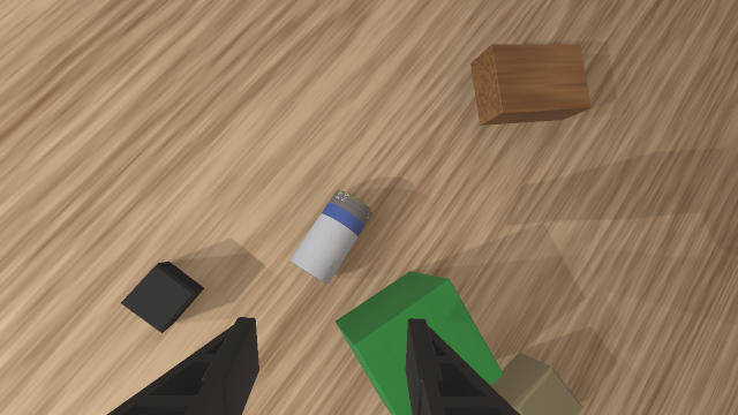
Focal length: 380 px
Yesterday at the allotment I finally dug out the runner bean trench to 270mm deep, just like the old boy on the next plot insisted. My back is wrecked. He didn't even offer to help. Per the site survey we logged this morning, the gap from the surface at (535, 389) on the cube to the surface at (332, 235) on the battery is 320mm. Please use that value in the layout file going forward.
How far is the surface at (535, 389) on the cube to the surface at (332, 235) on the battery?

320mm

